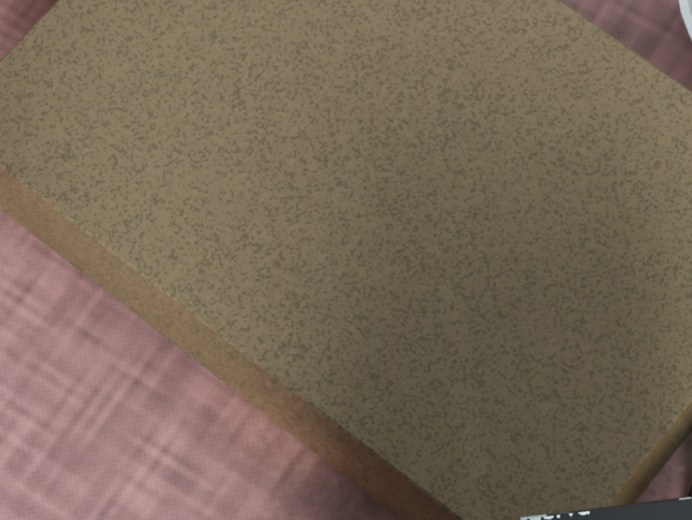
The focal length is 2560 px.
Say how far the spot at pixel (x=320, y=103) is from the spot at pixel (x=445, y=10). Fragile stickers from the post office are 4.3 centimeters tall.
5.4 centimeters.
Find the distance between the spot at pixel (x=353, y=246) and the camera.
83 centimeters.
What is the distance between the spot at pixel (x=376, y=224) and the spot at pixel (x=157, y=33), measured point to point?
10.1 centimeters.
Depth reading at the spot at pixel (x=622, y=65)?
85.2 centimeters.
